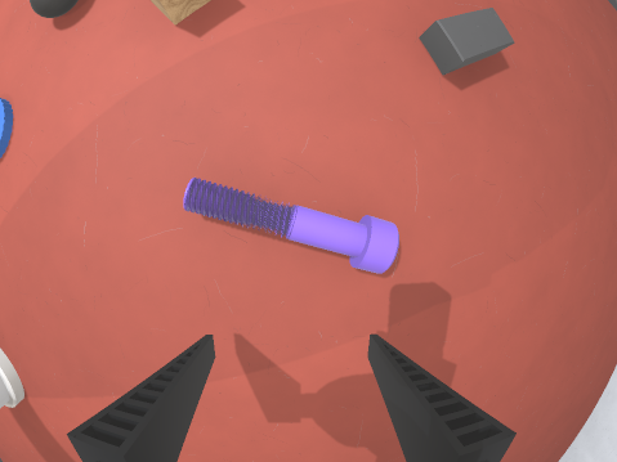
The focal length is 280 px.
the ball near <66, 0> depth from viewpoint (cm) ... 10.2
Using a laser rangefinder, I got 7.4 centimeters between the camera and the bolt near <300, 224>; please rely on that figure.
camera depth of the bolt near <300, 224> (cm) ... 7.4
